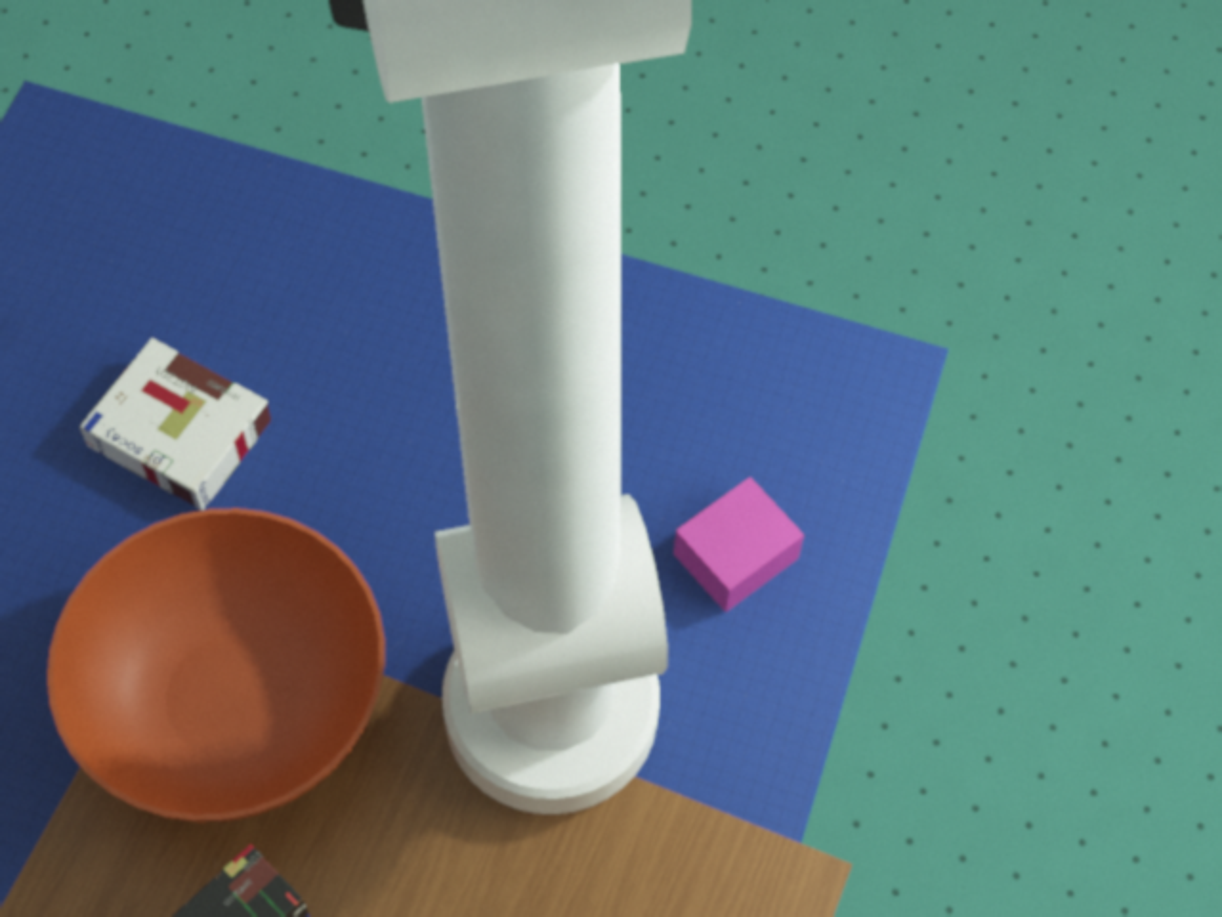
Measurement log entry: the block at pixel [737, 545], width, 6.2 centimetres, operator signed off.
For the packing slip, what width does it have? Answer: 6.2 centimetres
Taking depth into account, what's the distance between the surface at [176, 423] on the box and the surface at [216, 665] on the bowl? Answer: 15.4 centimetres
